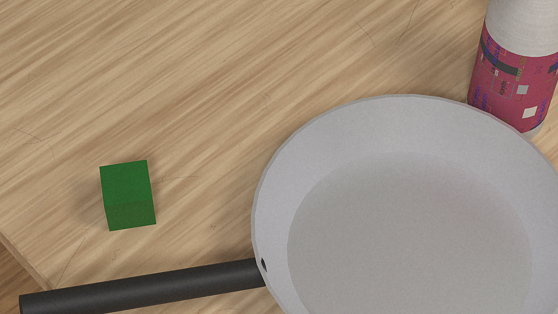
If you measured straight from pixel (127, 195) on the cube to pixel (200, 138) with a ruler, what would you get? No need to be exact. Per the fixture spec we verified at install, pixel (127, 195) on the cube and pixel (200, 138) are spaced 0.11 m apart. You said it's 0.11 m.
